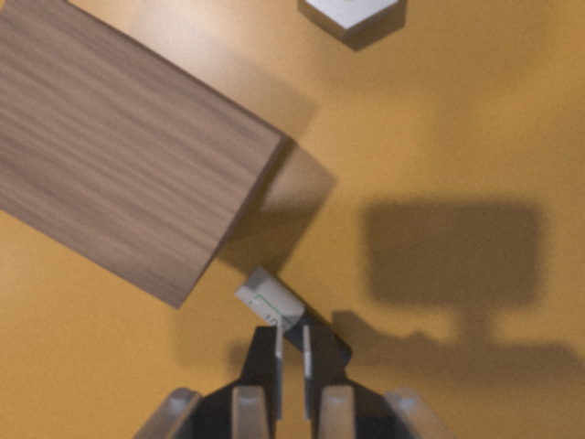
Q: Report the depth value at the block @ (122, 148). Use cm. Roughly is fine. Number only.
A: 9
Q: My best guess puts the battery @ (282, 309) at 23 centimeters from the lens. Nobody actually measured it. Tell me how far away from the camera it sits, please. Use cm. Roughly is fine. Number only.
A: 15
